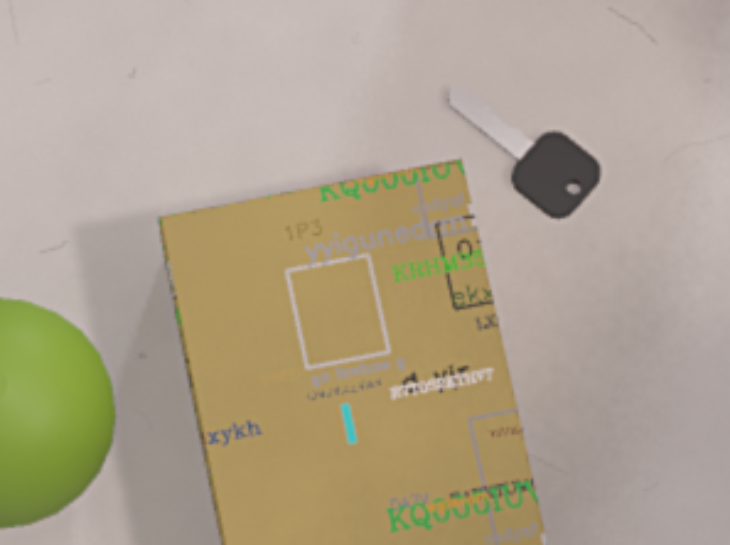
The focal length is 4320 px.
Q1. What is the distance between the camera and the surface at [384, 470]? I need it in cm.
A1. ~116.8 cm.

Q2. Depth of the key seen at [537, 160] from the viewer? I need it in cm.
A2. ~122.9 cm.

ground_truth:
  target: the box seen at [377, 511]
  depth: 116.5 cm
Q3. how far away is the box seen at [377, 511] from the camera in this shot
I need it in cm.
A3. 116.5 cm.

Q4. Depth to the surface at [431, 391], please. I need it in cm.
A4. ~117.5 cm.

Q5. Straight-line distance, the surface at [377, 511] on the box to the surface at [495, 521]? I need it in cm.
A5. ~3.2 cm.

